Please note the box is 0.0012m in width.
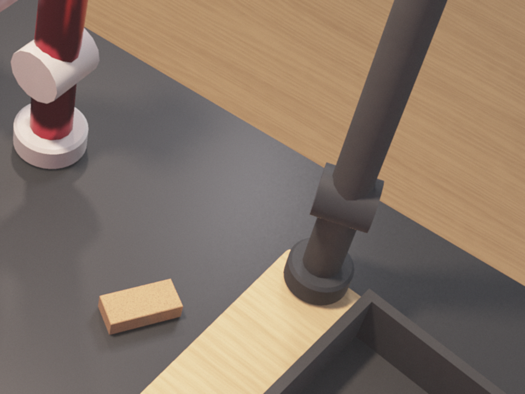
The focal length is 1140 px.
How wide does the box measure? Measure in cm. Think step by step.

0.0012m can't be right, so I'll go by the picture.
Depth ~ 128.1 cm
Edge pixels: (135, 287), (145, 325)
Apparent size = sqrt((145 - 135)**2 + (325 - 287)**2) = 39 px
Actual size = depth * apparent size / focal length = 128.1 * 39 / 1140 = 4.4 cm
